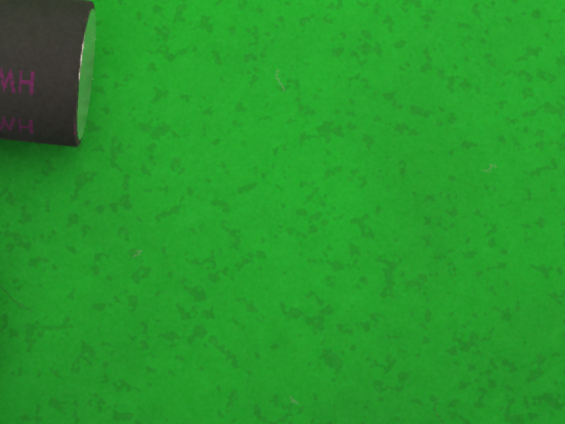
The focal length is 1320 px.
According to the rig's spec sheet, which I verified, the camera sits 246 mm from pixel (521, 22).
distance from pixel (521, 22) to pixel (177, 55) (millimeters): 64
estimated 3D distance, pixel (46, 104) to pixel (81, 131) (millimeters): 14
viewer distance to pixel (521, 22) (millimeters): 246
